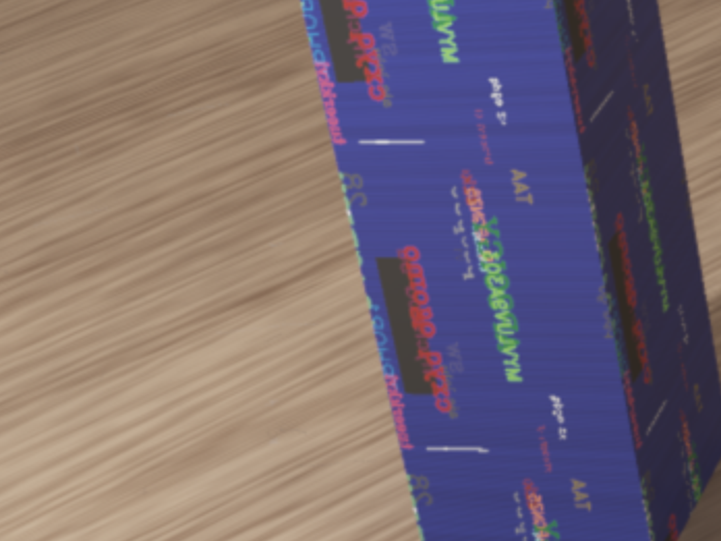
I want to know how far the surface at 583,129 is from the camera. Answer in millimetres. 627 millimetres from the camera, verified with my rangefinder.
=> You said it's 627 millimeters.
